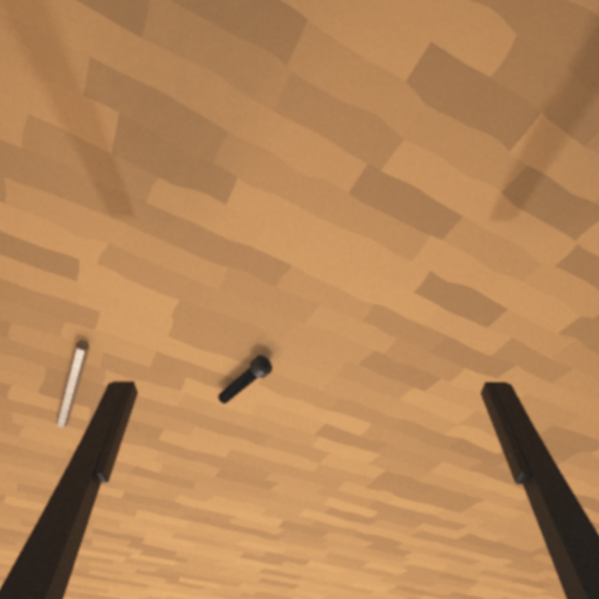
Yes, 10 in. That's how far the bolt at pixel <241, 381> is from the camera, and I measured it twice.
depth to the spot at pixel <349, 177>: 7.4 in.
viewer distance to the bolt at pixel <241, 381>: 10 in.
